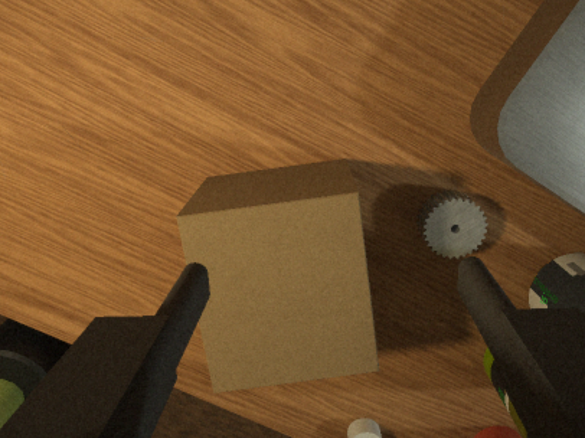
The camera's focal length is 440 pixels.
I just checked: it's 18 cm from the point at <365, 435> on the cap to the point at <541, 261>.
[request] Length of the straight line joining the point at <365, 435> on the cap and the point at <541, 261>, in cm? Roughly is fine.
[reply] 18 cm.
